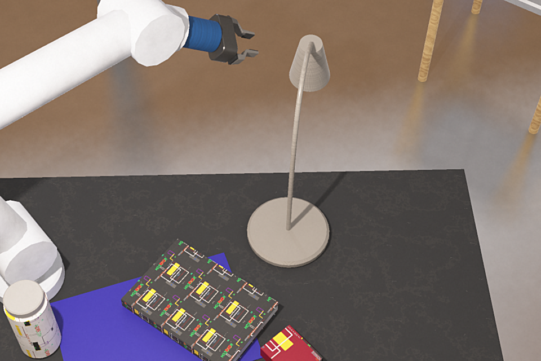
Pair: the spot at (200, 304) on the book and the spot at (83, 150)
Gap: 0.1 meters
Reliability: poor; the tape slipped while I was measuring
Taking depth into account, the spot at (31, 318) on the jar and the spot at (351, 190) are 0.7 meters apart.
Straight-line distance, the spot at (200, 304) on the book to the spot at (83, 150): 1.2 meters.
